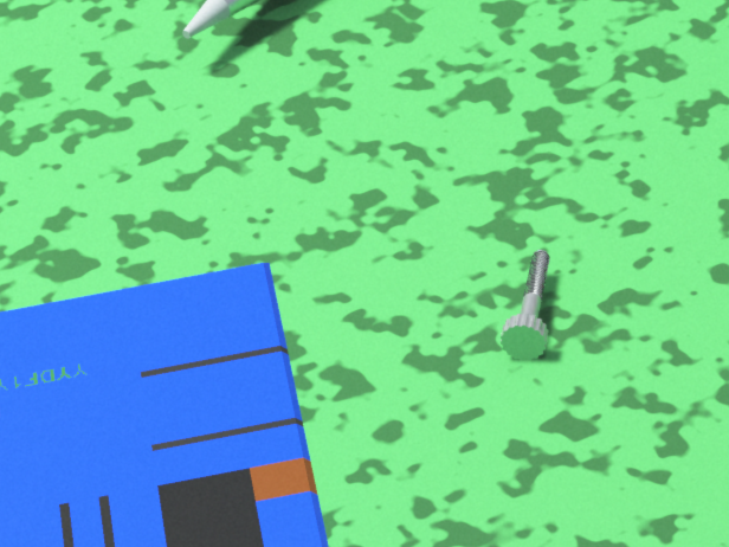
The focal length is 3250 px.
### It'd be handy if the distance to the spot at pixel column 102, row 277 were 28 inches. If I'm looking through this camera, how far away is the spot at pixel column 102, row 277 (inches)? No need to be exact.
21

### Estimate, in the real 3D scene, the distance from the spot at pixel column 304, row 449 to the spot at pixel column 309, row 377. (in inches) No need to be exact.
5

